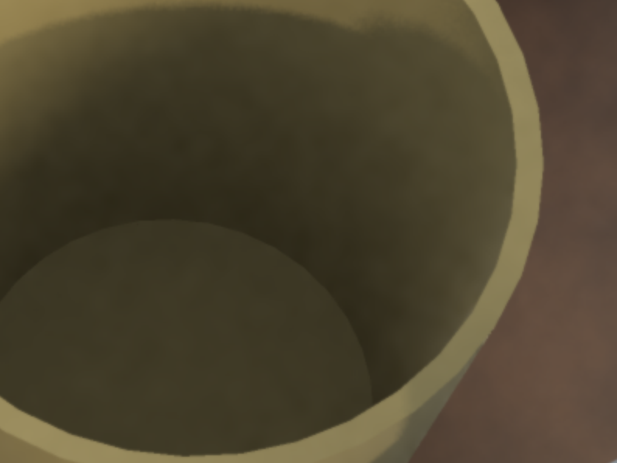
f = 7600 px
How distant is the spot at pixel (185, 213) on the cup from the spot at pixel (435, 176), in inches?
2.1 in.

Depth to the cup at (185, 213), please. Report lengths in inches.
36.7 in.

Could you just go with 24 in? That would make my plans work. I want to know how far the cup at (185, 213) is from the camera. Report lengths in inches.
36.7 in.

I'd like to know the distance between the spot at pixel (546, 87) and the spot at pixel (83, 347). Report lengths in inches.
2.7 in.

